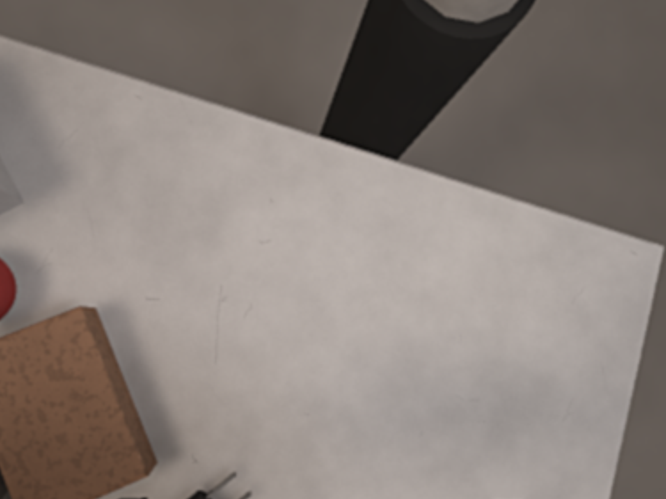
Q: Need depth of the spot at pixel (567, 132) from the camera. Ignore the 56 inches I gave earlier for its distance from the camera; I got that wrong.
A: Roughly 53.8 inches
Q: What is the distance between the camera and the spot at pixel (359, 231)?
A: Roughly 13.4 inches
